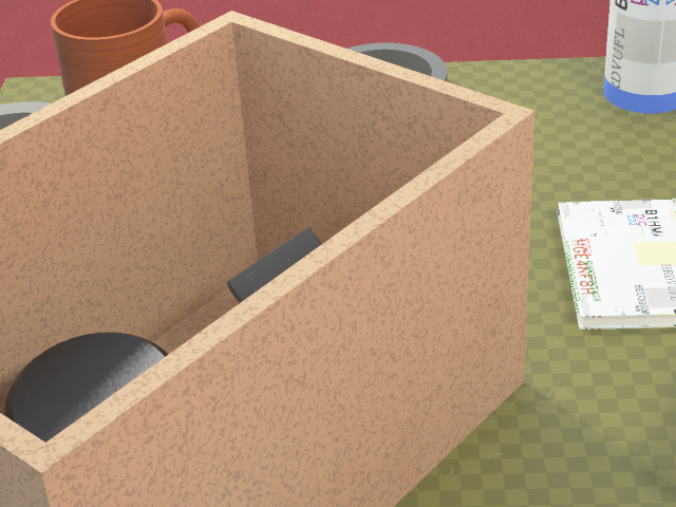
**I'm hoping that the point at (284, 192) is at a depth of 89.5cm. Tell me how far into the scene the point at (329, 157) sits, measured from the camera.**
71.5cm

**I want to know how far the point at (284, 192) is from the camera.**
75.7cm

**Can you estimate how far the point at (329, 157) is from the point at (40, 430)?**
22cm

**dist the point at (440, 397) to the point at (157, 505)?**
19.4cm

